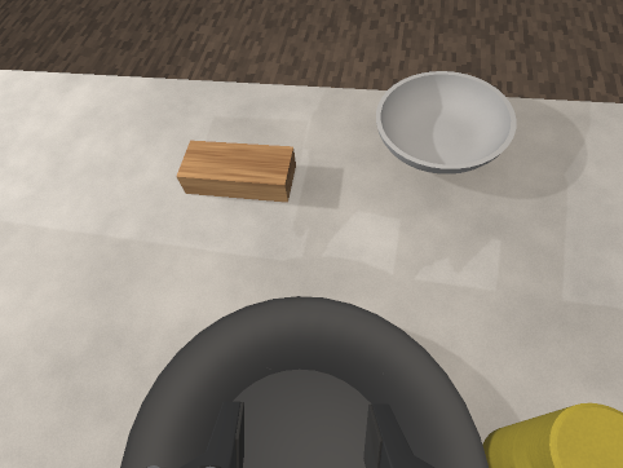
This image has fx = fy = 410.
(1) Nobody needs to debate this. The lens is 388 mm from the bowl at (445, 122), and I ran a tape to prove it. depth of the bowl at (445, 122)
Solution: 388 mm
